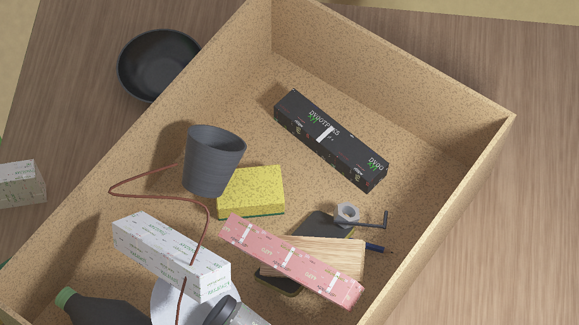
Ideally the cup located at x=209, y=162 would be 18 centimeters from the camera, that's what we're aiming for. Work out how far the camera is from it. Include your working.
True size ≈ 10.5 cm
Edge pixels: (190, 192), (222, 128)
Size in the image = √((222 − 190)² + (192 − 128)²) = 72 px
Focal length ≈ 950 px
Depth = focal length × true size / size in the image = 950 × 10.5 / 72 = 138.5 cm
